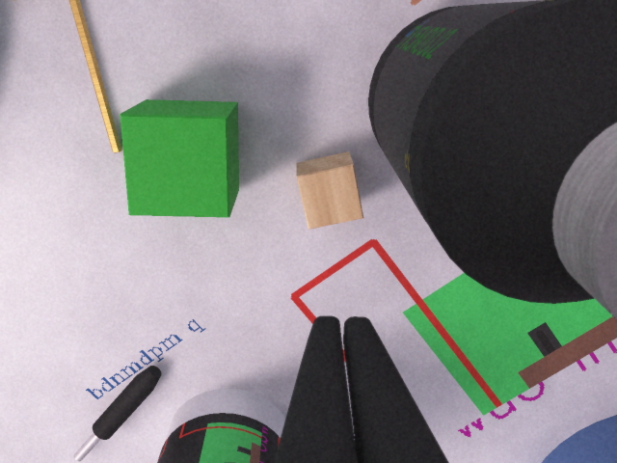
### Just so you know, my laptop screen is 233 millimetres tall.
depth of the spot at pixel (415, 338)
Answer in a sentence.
Seen from the camera, the spot at pixel (415, 338) lies at a depth of 219 millimetres.

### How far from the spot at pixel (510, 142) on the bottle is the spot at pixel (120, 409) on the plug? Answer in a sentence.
A straight line from the spot at pixel (120, 409) on the plug to the spot at pixel (510, 142) on the bottle would be 185 millimetres long.

